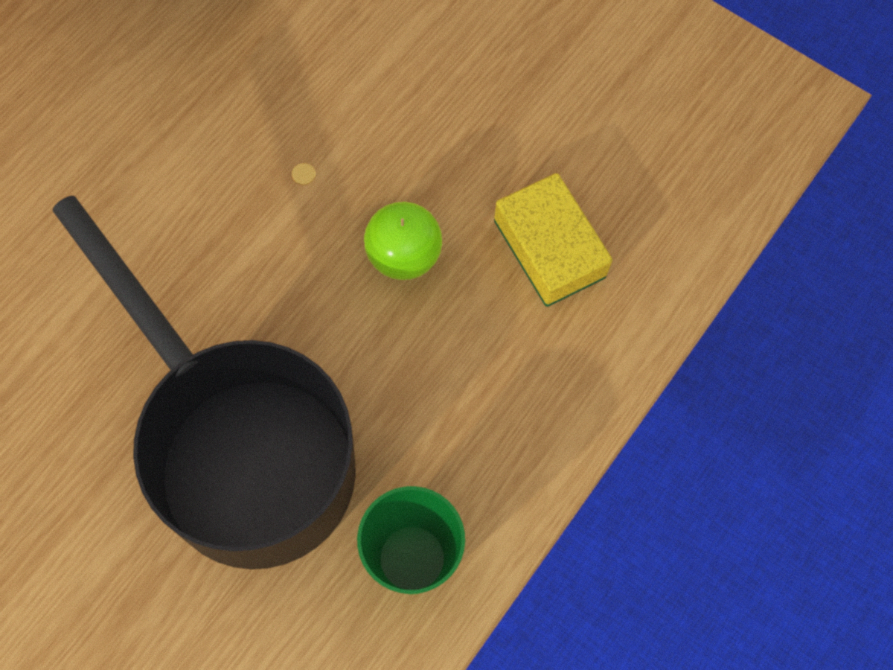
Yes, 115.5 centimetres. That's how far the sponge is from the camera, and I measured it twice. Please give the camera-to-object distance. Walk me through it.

Distance from the camera = 115.5 cm (given)
No estimate is needed, so the answer is 115.5 cm.
